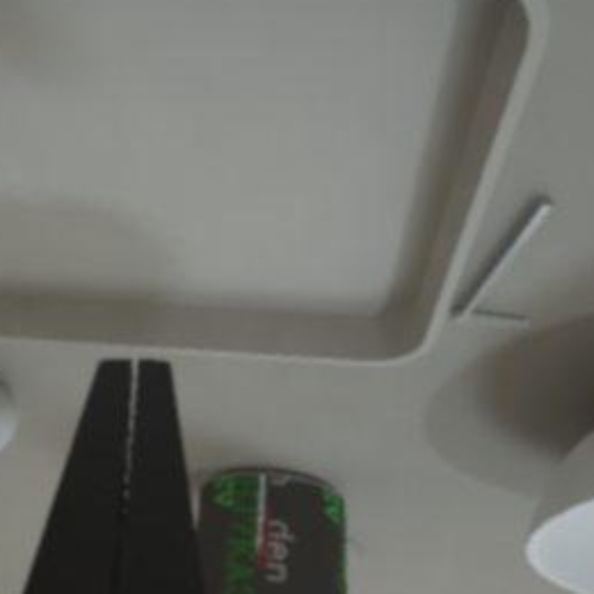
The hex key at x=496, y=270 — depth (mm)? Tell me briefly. The hex key at x=496, y=270 sits about 193mm away.
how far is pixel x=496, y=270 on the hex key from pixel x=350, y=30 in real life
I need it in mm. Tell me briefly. Close to 83mm.
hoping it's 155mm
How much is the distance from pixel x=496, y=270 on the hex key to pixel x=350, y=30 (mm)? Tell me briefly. The distance is about 83mm.
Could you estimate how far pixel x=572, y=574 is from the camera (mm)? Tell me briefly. Estimated at 280mm.
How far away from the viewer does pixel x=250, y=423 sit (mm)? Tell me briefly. Estimated at 291mm.
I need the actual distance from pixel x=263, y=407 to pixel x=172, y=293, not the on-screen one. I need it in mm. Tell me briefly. Around 85mm.
